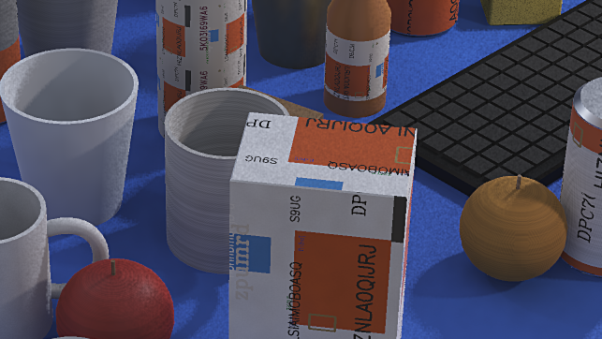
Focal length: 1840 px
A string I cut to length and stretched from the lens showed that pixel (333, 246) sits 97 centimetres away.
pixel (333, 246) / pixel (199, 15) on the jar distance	29.5 centimetres
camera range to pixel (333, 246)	97 centimetres
